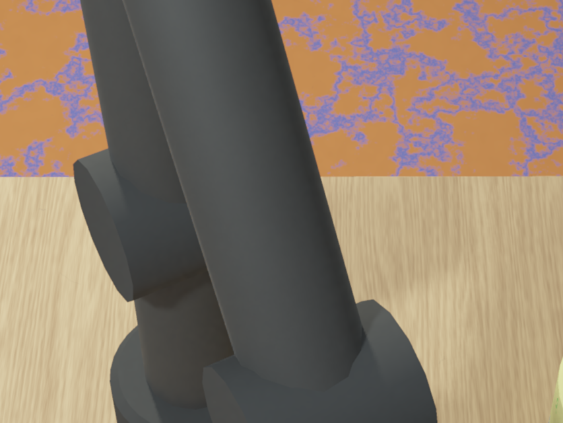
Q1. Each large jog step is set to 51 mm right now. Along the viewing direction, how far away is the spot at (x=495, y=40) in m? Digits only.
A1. 2.133

